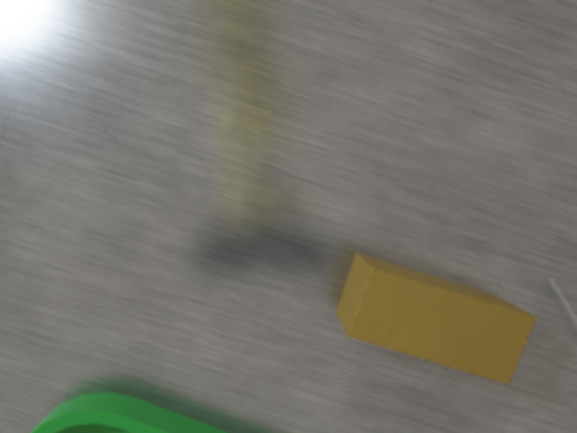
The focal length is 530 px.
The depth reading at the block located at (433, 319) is 24.5 cm.
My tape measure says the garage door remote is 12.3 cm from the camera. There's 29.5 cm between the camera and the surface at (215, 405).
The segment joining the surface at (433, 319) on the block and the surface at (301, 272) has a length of 7.6 cm.
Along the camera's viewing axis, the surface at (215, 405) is 29.5 cm out.
